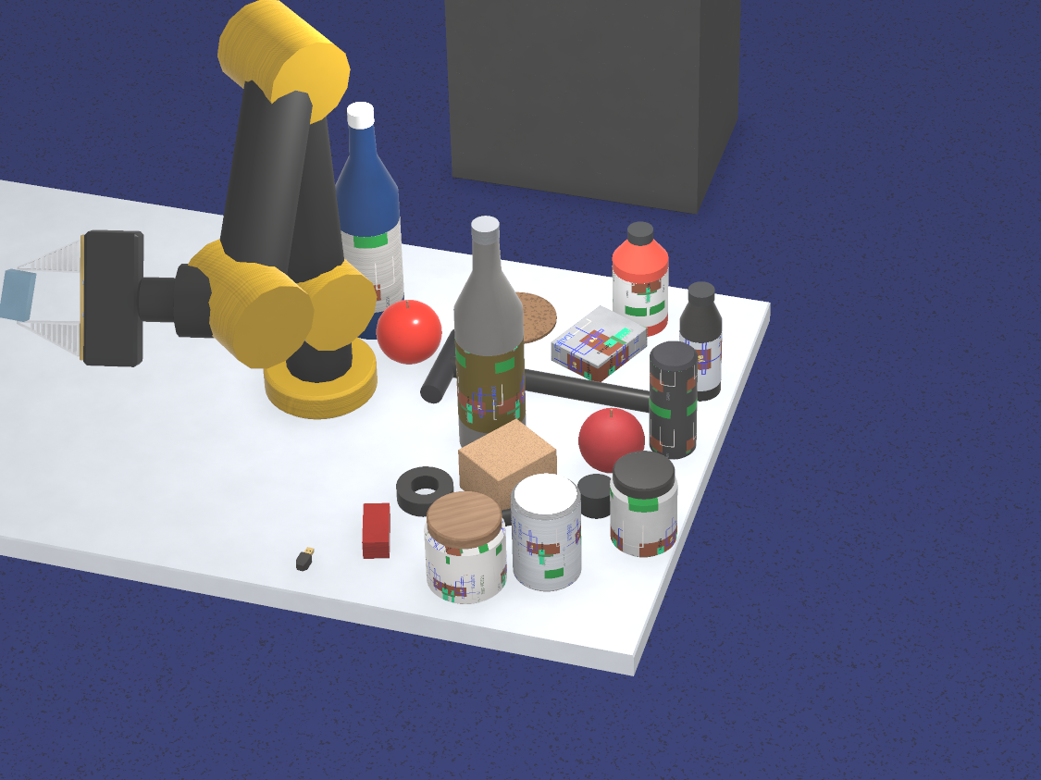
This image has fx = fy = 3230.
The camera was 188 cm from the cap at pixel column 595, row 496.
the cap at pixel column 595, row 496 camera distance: 188 cm
